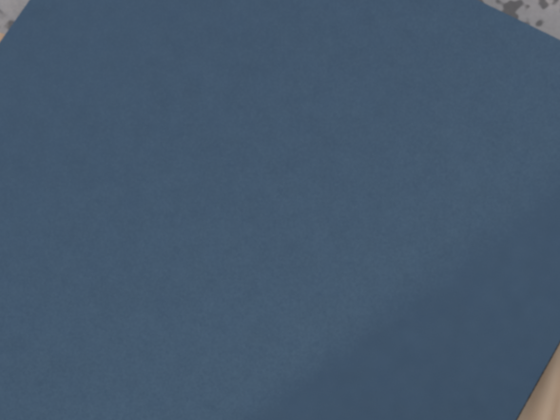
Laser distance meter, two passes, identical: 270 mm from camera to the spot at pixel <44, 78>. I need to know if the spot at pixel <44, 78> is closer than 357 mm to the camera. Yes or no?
yes
